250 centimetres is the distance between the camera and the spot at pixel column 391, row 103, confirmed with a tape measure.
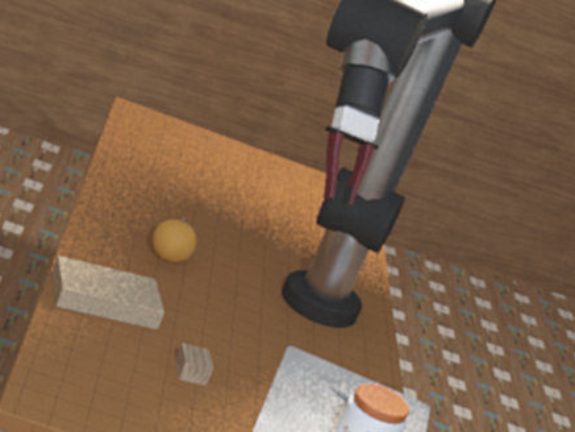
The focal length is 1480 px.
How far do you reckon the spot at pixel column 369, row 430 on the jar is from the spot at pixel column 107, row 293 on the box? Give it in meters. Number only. 0.48
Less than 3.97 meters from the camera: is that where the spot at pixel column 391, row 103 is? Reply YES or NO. YES.
